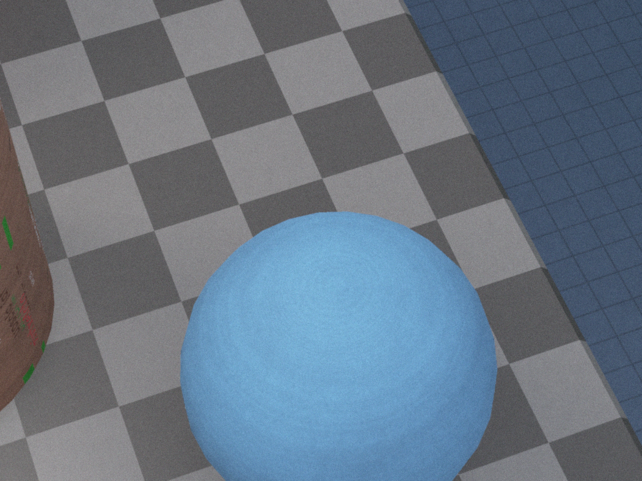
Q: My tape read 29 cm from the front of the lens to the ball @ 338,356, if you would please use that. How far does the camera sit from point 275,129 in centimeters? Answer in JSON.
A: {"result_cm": 39.1}
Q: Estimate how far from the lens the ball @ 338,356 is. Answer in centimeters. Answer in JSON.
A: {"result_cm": 29}
